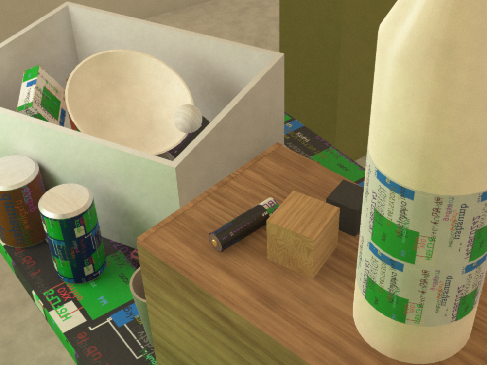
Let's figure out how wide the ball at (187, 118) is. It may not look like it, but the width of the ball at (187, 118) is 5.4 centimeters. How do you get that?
True size = 5.4 cm (your figure)
No estimate is needed, so the answer is 5.4 cm.
